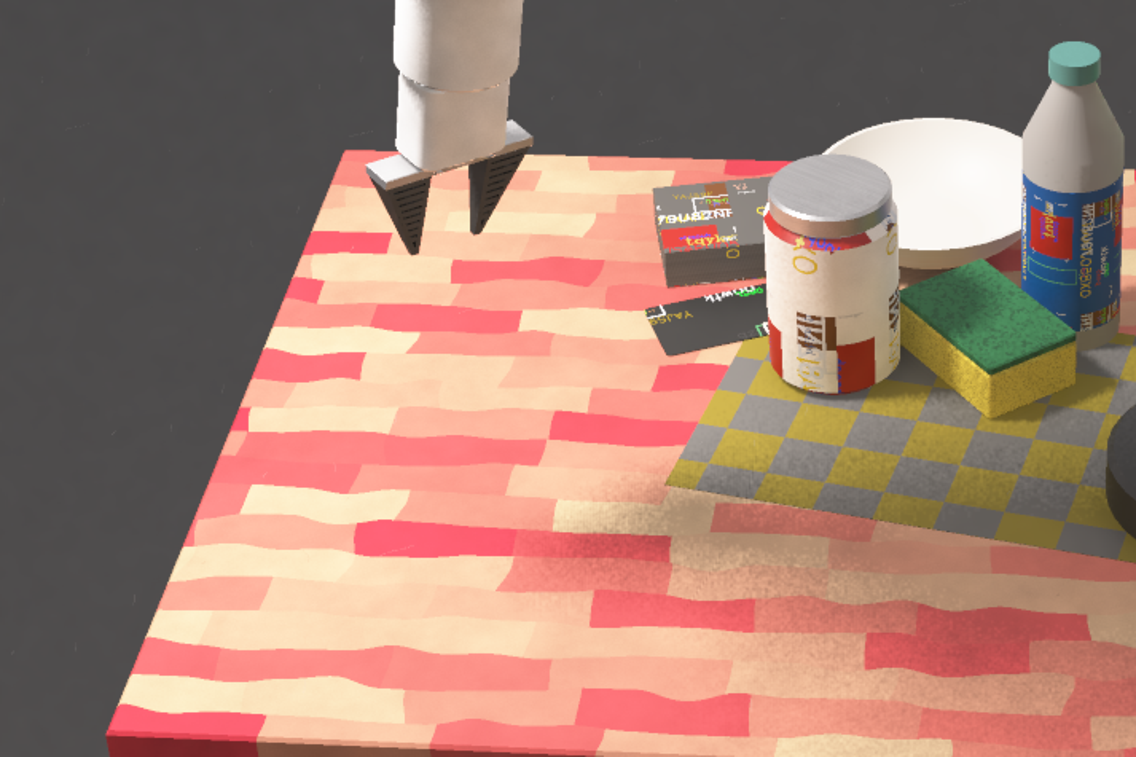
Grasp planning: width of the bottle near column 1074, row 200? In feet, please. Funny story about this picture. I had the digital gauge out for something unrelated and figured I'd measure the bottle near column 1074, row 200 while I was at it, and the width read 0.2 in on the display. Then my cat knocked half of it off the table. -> About 0.2 ft, going by the photo. Is 0.2 in a typo?
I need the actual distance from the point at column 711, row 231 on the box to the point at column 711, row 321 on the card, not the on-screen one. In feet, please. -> Roughly 0.2 ft.
